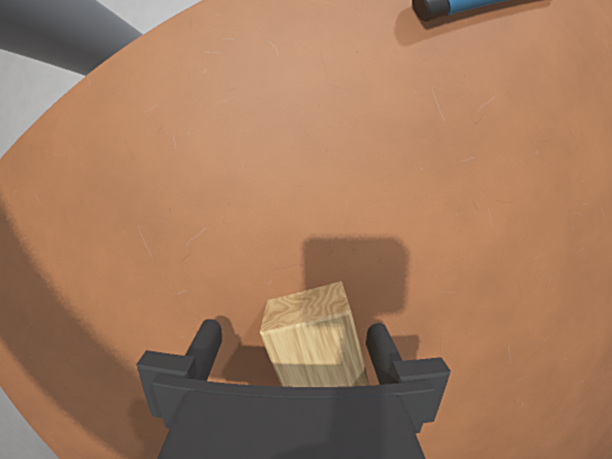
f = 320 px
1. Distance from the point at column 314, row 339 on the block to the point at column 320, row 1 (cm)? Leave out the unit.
15.8
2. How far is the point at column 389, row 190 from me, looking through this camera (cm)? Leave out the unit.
15
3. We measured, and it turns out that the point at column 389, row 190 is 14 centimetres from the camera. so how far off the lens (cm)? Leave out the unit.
14
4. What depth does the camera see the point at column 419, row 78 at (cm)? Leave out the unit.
12.9
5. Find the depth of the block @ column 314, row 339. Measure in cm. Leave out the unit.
11.9
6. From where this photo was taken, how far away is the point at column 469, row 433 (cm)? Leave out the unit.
17.7
